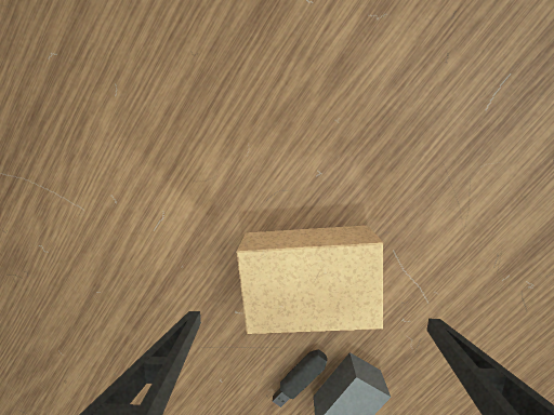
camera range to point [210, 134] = 17 cm
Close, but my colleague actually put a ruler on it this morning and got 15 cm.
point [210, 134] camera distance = 15 cm
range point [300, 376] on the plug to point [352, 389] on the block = 3 cm
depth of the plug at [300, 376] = 17 cm
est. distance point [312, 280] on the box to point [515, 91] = 14 cm
